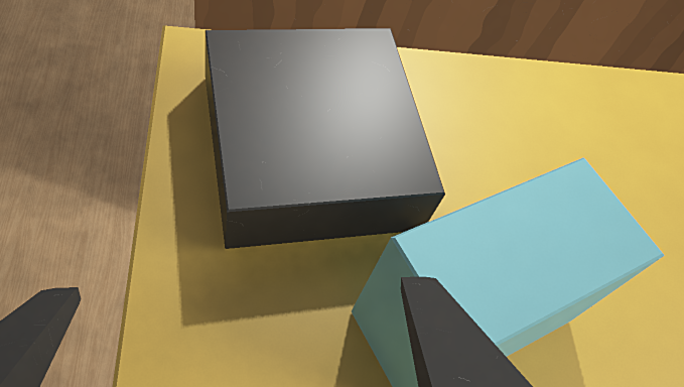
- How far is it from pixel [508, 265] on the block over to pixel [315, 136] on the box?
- 112 mm
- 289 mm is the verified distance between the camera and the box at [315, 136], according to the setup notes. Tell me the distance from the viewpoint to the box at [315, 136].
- 289 mm
